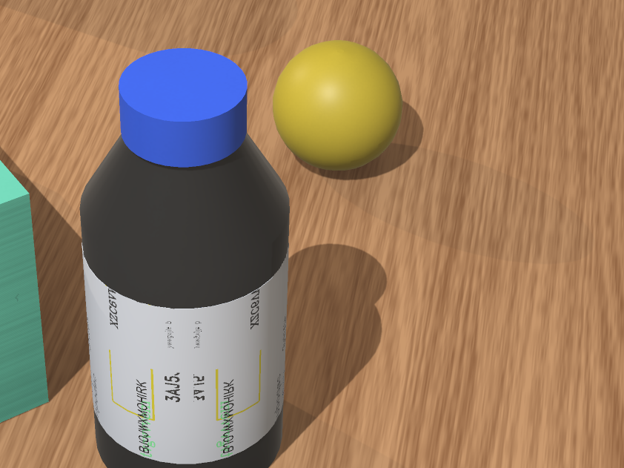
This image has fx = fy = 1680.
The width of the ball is 4cm.
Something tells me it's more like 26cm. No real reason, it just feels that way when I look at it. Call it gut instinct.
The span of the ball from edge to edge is 4cm.
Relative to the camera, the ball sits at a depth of 53cm.
